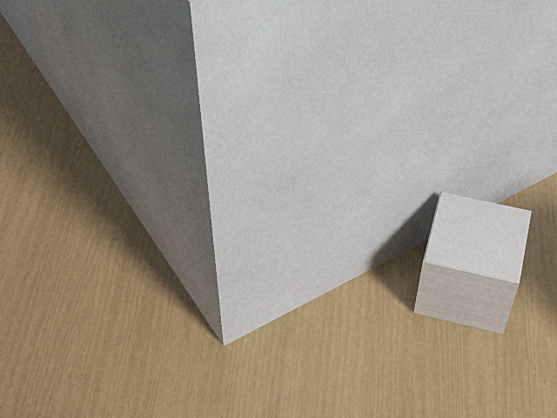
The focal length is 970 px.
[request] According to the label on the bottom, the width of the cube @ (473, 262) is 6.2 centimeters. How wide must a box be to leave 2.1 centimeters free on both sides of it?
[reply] 10.4 centimeters
